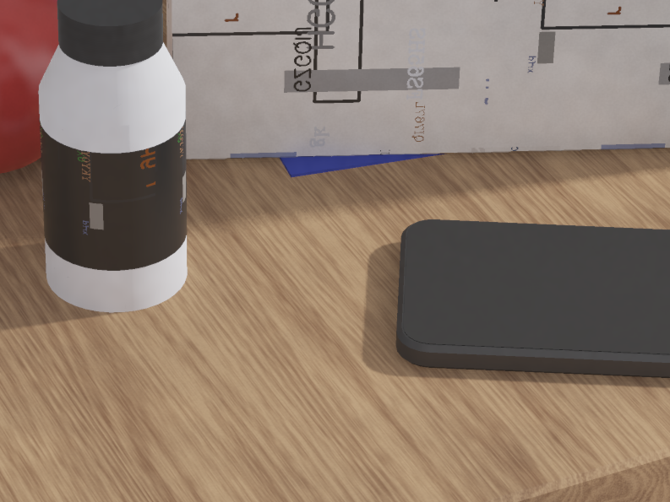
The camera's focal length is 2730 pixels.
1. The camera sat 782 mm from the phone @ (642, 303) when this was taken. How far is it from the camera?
I'll go with the given 782 mm.
